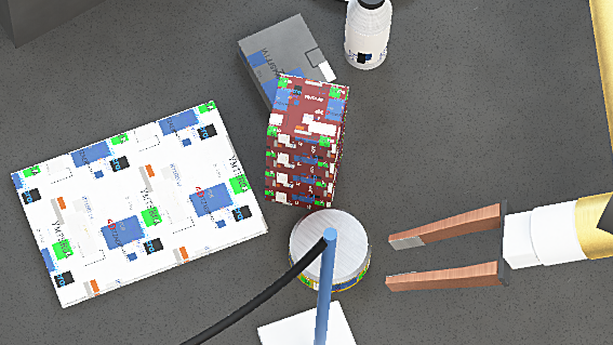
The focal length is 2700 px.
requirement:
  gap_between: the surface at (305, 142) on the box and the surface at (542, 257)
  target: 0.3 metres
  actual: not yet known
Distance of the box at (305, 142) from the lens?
Approximately 2.68 metres
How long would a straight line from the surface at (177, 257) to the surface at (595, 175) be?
Approximately 0.45 metres
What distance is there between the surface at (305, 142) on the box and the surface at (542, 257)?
Approximately 0.26 metres
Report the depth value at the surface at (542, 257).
Approximately 2.65 metres
